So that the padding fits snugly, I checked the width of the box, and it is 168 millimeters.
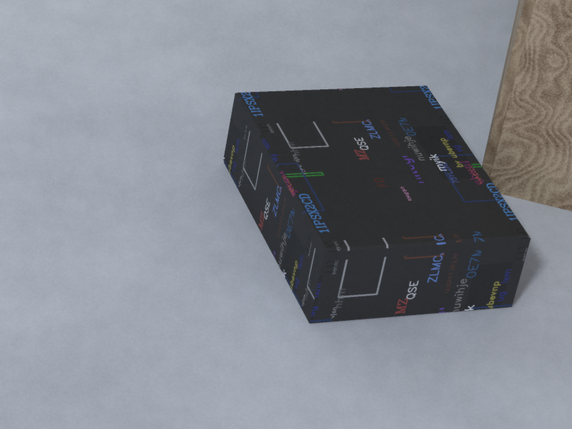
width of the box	168 millimeters.
